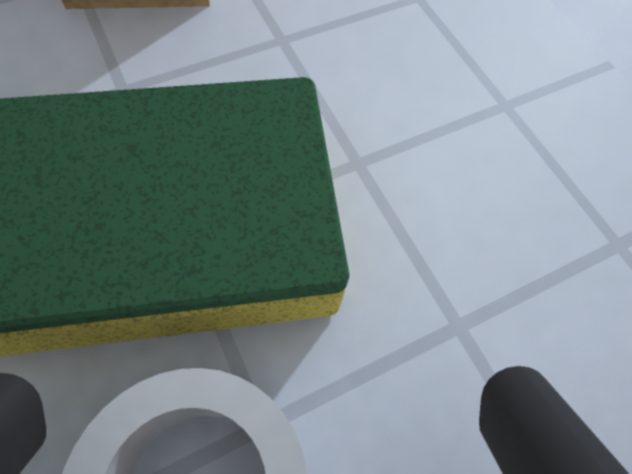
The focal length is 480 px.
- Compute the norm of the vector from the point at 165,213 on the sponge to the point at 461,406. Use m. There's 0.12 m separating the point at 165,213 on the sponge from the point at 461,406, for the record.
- 0.12 metres
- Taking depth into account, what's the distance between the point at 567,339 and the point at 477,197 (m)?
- 0.066 metres
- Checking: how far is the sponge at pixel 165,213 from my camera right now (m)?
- 0.154 metres
